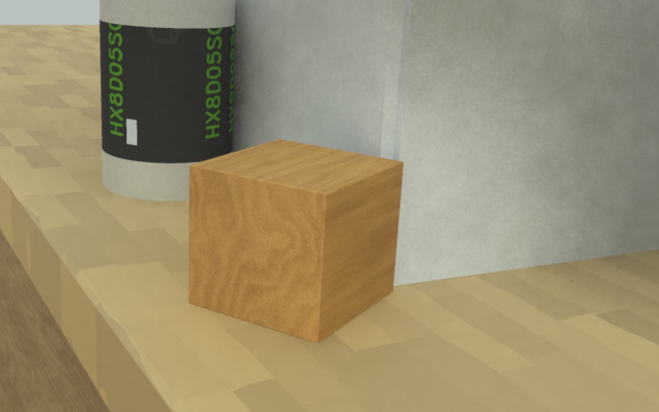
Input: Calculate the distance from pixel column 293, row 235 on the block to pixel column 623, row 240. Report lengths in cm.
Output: roughly 13.9 cm
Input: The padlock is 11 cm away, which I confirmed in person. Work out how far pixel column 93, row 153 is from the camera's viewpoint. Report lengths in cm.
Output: roughly 39.6 cm
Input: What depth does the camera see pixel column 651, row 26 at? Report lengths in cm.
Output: roughly 27.6 cm
